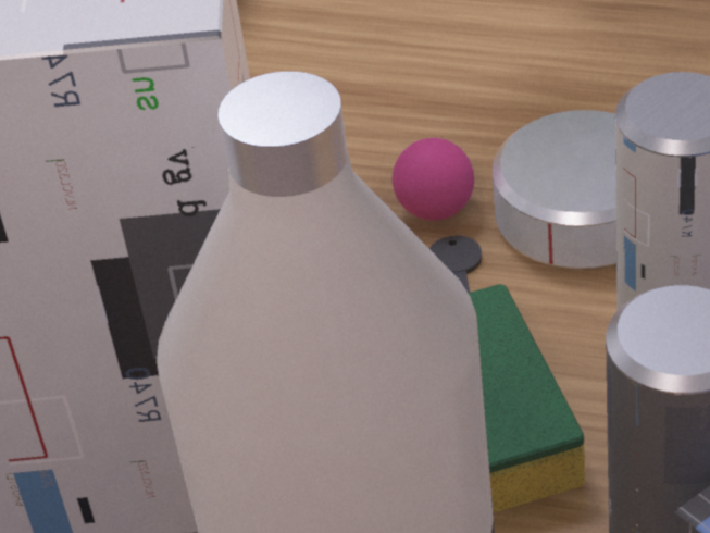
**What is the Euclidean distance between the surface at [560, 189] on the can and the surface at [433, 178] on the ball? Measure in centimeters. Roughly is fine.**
6

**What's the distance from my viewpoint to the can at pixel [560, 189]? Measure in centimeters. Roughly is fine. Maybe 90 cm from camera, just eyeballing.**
85

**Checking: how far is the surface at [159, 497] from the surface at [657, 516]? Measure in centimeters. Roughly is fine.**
18

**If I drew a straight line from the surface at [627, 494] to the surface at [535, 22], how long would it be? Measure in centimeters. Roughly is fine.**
41

